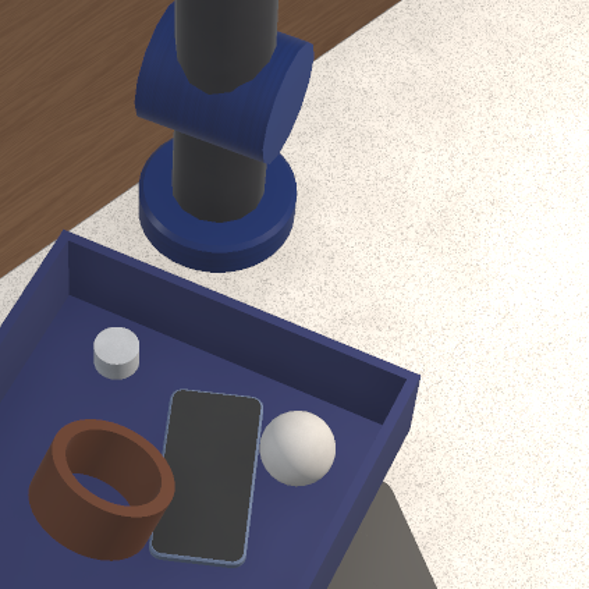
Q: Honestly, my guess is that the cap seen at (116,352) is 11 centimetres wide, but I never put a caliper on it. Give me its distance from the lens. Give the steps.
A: Actual size: about 3.5 cm
Opposite edges: (93, 353), (138, 353)
Size in pixels = 138 - 93 = 45 px
Focal length: about 2340 px
Depth = focal length * actual size / size in pixels = 2340 * 3.5 / 45 = 182.0 cm
